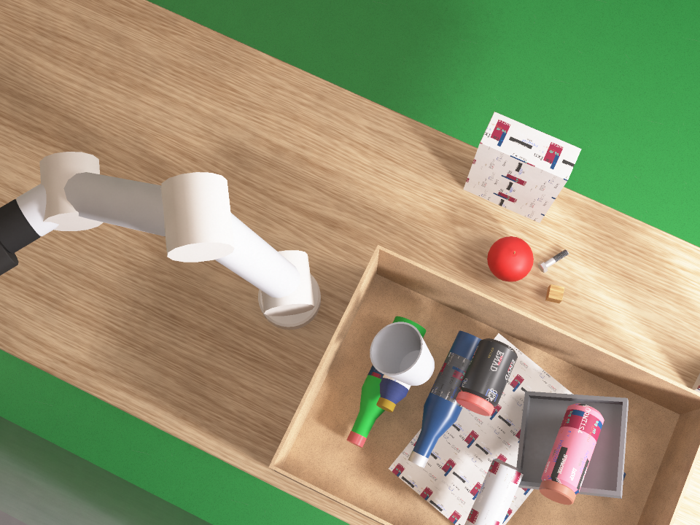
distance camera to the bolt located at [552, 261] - 1.74 m
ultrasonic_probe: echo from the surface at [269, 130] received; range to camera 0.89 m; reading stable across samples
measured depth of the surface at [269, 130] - 0.89 m
